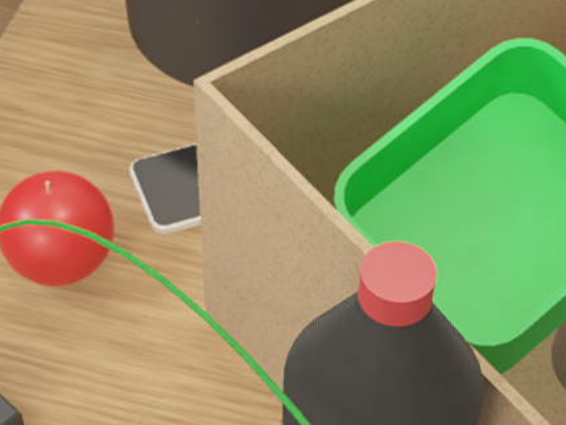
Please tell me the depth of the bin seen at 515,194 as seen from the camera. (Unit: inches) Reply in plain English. Close to 31.2 inches.
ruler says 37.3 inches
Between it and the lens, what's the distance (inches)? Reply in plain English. According to the information above, 37.3 inches.
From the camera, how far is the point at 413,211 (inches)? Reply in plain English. Depth: 37.3 inches.
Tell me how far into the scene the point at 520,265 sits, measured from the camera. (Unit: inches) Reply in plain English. The camera is 36.4 inches from the point at 520,265.
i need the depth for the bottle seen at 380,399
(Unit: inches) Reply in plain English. The camera is 25.1 inches from the bottle seen at 380,399.
